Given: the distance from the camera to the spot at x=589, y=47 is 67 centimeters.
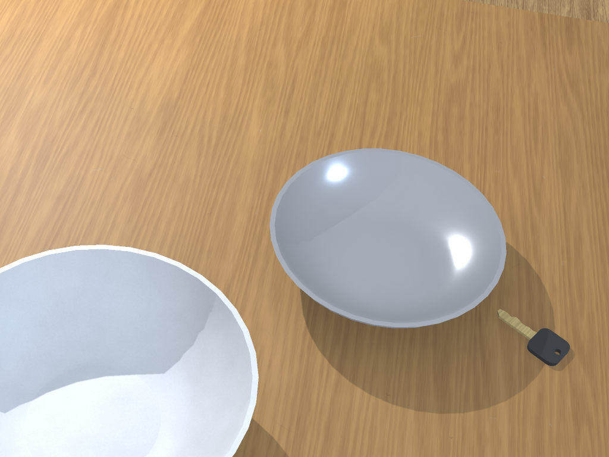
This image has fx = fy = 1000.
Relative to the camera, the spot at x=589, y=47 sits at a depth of 67 centimeters.
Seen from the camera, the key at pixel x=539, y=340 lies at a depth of 49.9 centimeters.
